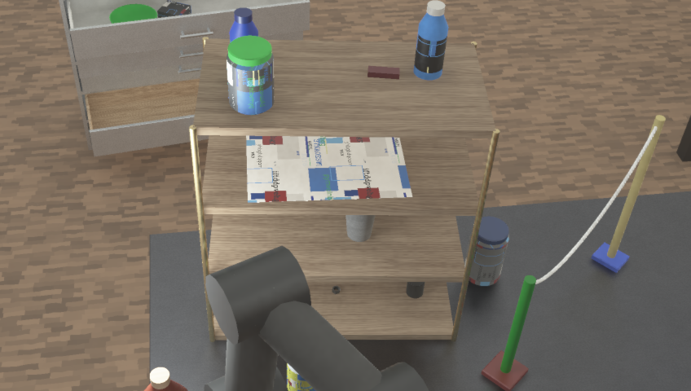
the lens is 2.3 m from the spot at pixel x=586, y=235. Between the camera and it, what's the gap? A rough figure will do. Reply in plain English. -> It's 2.3 m.
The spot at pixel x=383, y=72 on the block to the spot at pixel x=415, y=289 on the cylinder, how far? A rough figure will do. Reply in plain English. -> It comes to 0.7 m.
